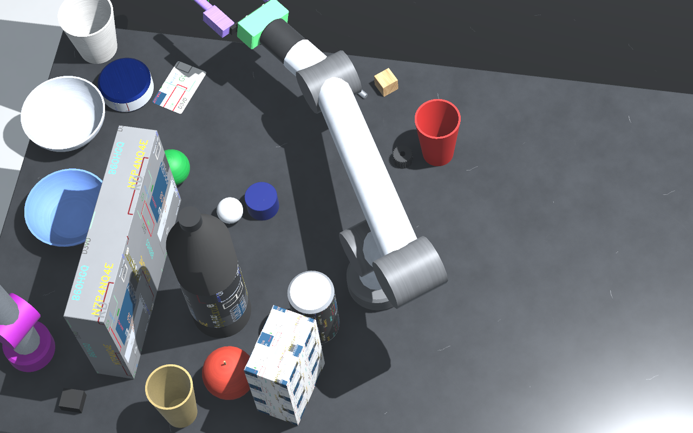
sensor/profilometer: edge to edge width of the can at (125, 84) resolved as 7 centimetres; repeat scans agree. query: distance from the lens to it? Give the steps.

Physical span ≈ 7.0 cm, as given
Endpoints: (102, 95), (150, 73)
Span in pixels = √((150 − 102)² + (95 − 73)²) = 53 px
Focal length ≈ 1490 px
Depth = focal length × physical span ÷ span in pixels = 1490 × 7.0 ÷ 53 = 196.8 cm
